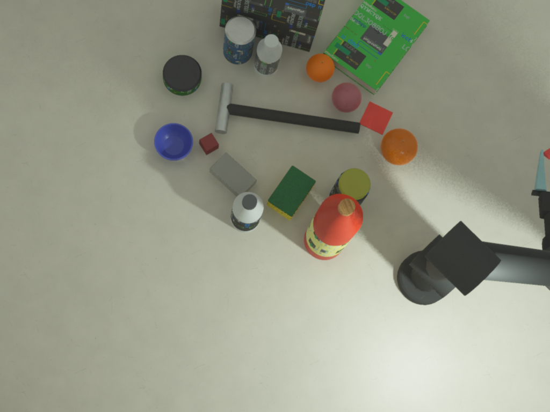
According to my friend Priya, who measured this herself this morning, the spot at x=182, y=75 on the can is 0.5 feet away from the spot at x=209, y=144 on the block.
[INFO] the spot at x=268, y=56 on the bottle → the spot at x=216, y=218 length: 1.1 feet
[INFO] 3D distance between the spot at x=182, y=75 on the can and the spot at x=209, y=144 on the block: 0.5 feet
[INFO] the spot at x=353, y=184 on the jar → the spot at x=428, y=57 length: 1.3 feet
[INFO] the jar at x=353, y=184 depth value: 6.3 feet
